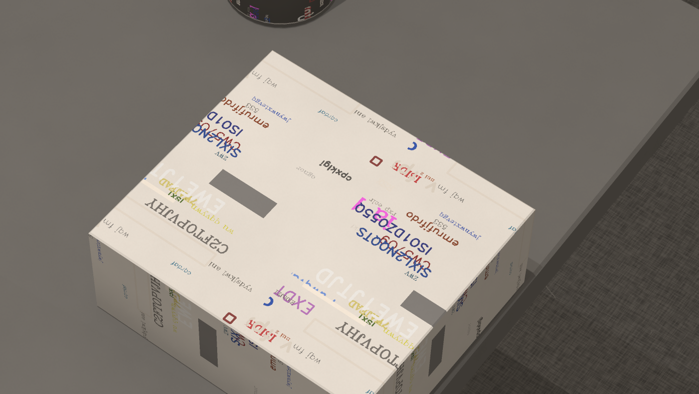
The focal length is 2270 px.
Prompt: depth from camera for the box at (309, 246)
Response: Looks like 110.7 cm.

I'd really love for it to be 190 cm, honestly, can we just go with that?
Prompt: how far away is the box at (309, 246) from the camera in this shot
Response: Depth: 110.7 cm.

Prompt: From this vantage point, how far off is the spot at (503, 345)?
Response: 207.2 cm from the camera.

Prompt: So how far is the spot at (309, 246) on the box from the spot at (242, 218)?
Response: It's about 3.7 cm.

